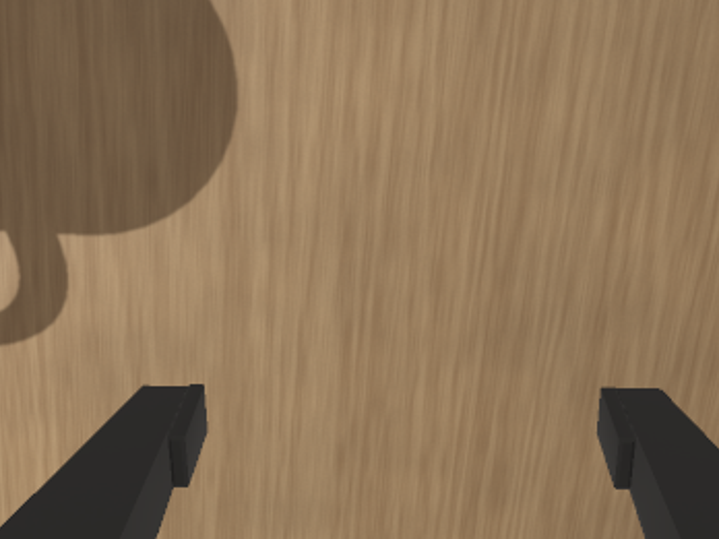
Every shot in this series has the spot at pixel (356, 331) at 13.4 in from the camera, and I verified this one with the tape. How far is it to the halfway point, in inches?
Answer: 6.7
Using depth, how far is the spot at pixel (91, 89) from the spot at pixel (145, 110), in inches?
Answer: 0.7
